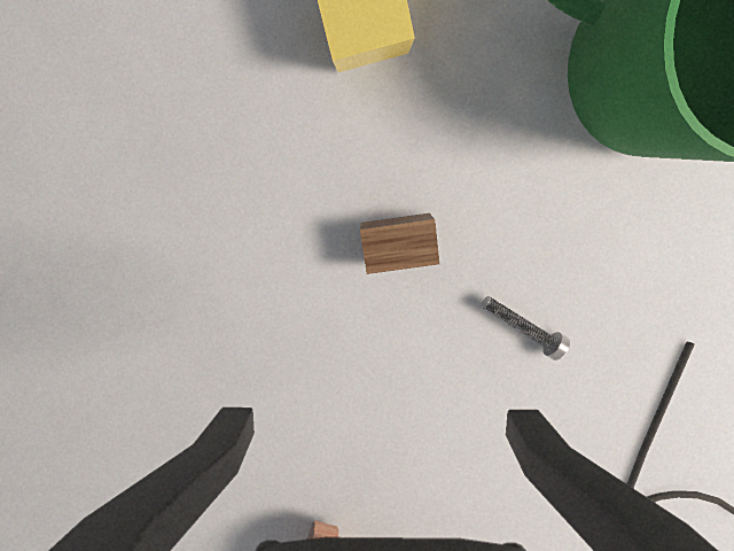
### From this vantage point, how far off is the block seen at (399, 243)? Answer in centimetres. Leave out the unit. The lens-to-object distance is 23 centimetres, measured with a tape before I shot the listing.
23

